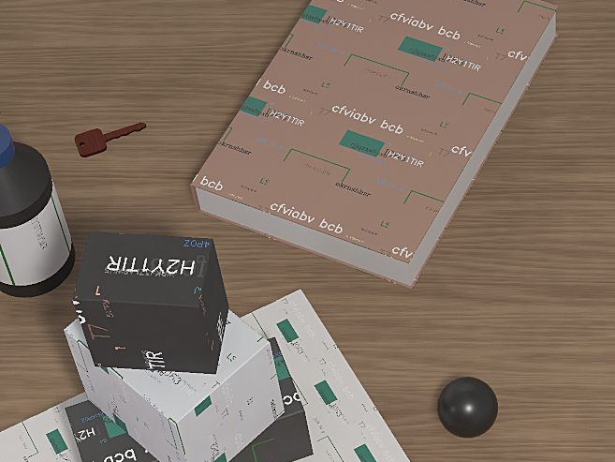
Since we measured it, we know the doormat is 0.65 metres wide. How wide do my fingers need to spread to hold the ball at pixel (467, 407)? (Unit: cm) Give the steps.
Distance from the camera ≈ 145.6 cm
Opposite edges: (446, 386), (488, 428)
Apparent span = √((488 − 446)² + (428 − 386)²) = 59 px
Focal length ≈ 2260 px
Real span = distance from the camera × apparent span / focal length = 145.6 × 59 / 2260 = 3.8 cm
